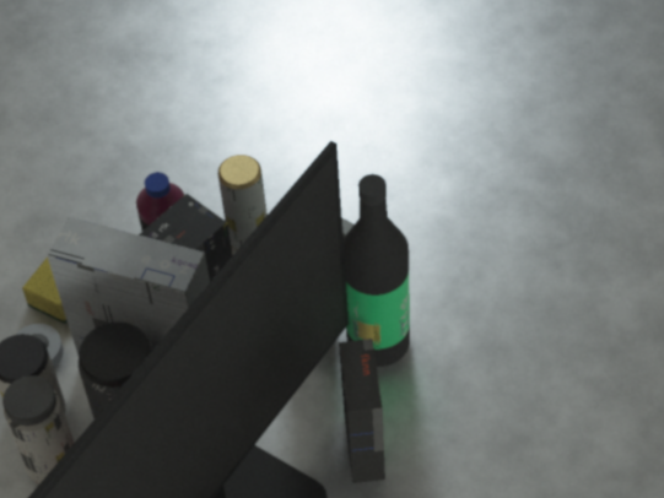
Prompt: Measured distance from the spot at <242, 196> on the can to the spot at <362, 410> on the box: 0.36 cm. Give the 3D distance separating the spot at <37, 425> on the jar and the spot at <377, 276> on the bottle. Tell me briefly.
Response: Roughly 0.4m in a straight line.

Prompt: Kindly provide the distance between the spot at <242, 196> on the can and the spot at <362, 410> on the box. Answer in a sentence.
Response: I think there's been a mix-up: it looks like 0.36m, not 0.36 cm.

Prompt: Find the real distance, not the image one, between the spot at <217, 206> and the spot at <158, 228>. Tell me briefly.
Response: Somewhere around 0.21m.

